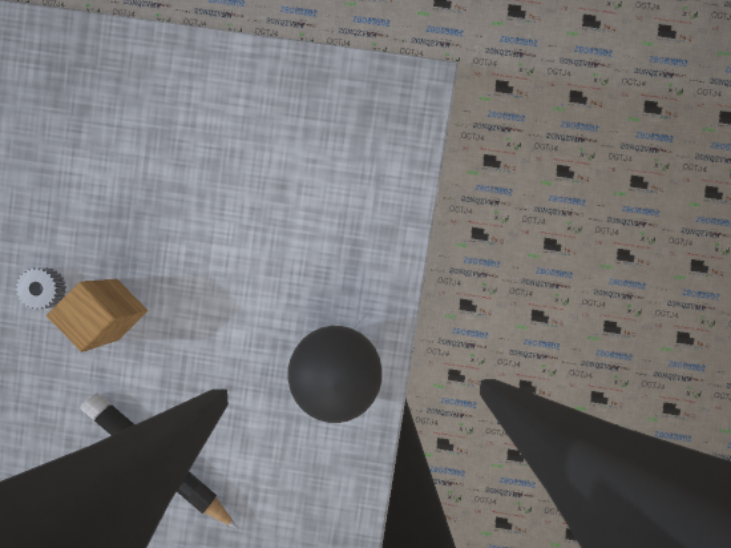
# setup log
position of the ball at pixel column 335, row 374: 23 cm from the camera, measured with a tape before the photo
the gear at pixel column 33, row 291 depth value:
28.3 cm
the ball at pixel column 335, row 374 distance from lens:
23 cm
